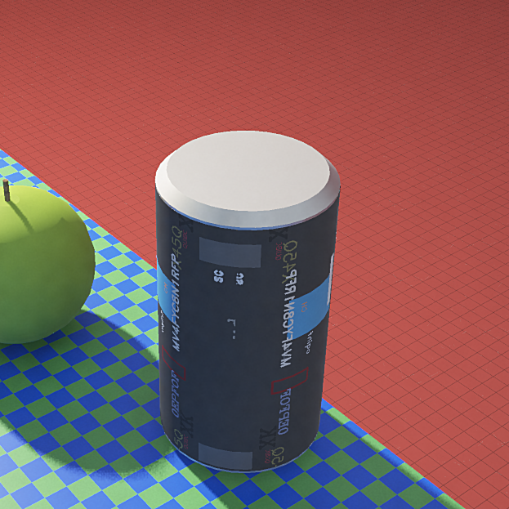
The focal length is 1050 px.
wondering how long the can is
13.2 centimetres

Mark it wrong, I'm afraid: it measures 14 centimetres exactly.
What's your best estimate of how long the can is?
14 centimetres

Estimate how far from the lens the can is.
38.4 centimetres

